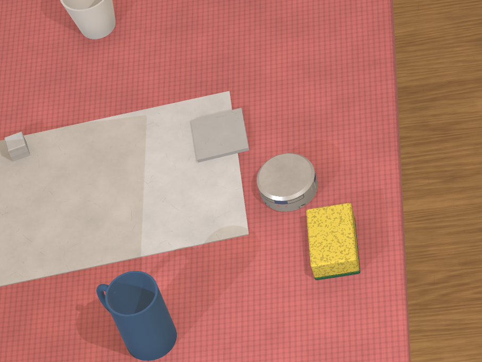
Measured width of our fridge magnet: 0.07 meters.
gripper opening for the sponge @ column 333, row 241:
0.07 meters
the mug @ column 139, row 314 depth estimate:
2.83 meters
